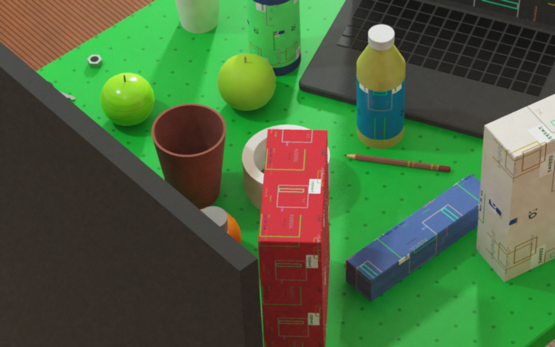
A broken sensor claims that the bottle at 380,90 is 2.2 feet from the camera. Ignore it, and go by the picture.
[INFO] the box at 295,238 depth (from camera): 6.3 feet
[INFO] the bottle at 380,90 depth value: 7.3 feet
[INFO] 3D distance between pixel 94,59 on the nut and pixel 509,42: 1.7 feet
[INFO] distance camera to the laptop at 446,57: 7.9 feet
